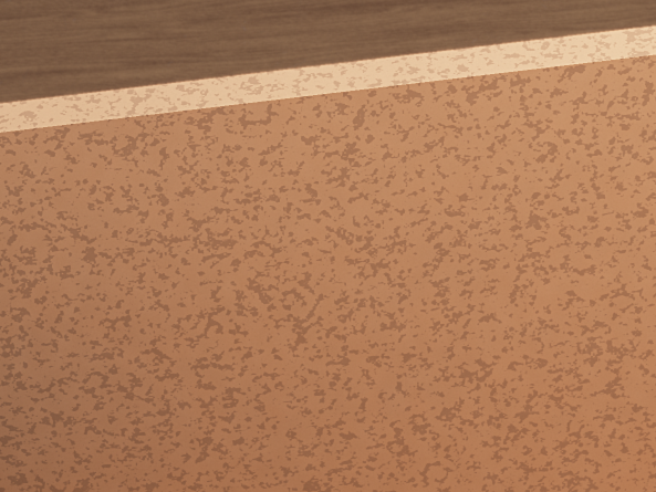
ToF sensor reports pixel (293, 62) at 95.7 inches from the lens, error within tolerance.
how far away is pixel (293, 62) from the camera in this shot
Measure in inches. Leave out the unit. 95.7
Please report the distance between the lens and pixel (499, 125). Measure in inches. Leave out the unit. 26.1
